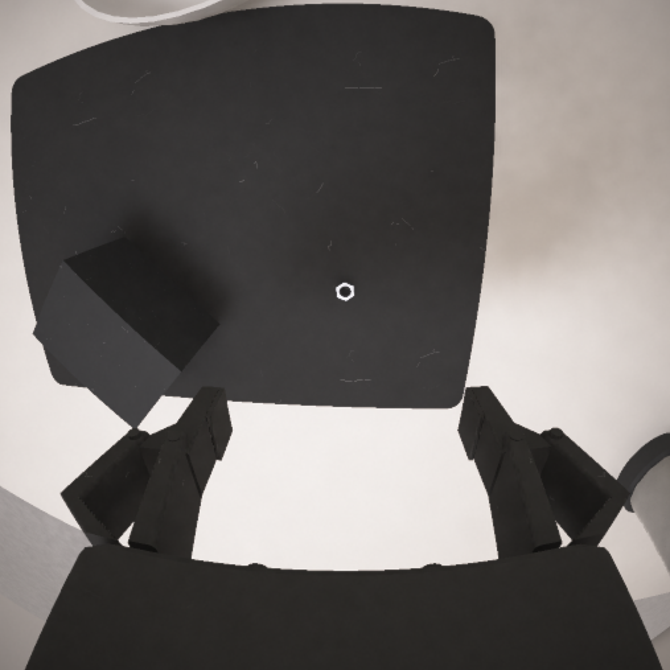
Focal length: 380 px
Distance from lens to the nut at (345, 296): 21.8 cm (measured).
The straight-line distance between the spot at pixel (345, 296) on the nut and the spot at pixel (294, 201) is 6.1 cm.
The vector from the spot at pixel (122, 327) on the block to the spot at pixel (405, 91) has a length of 18.9 cm.
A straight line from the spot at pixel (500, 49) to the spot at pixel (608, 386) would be 24.7 cm long.
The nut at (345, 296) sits 21.8 cm from the camera.
